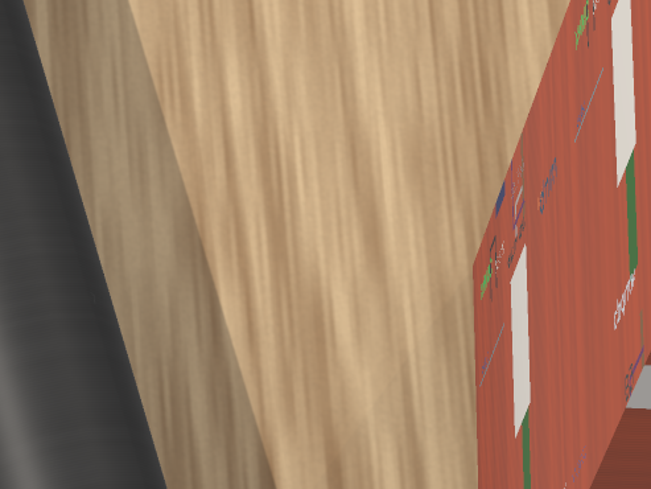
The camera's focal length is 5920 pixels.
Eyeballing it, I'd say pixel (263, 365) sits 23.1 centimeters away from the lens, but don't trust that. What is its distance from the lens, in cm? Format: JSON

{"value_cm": 71}

